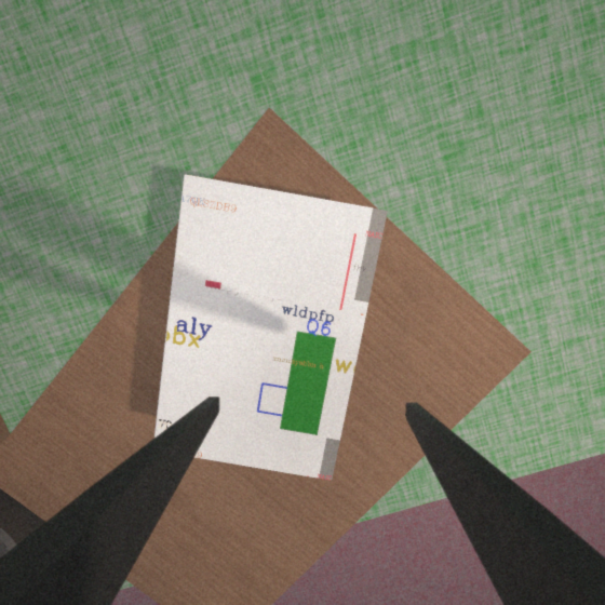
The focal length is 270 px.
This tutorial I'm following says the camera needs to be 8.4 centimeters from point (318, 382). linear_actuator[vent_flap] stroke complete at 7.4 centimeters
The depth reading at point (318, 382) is 17.3 centimeters.
